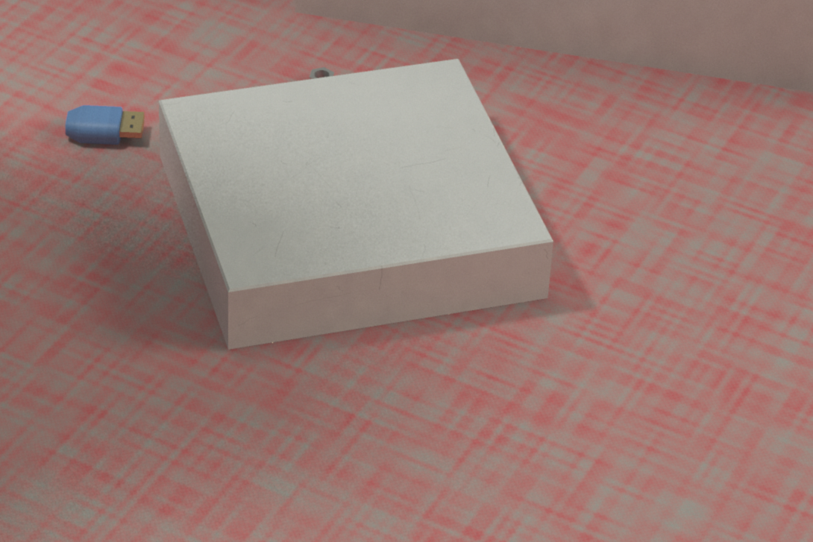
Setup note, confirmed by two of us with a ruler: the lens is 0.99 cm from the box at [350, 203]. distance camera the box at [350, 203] It looks closer to 0.995 m, so I'd double-check that 0.99 cm.
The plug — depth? approx. 1.061 m
